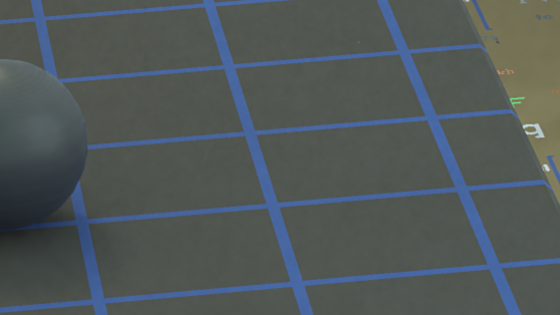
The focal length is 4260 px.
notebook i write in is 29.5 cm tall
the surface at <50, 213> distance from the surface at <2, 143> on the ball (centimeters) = 2.5
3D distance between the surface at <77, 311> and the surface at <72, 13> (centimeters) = 18.8
